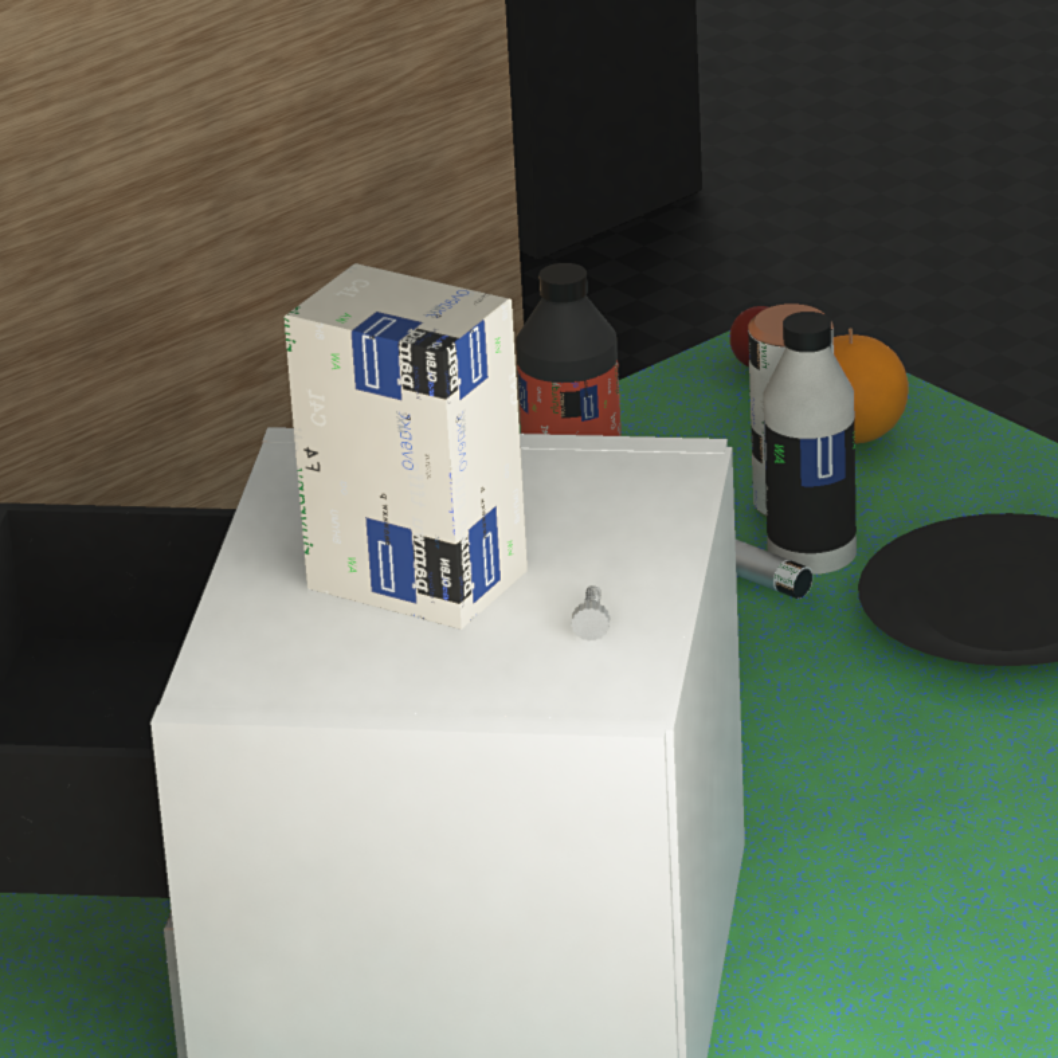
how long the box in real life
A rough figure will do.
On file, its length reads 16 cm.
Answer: 16 cm
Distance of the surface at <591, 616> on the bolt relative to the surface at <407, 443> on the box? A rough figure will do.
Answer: roughly 12 cm
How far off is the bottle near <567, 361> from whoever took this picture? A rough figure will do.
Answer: roughly 262 cm
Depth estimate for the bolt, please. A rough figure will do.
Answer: roughly 207 cm
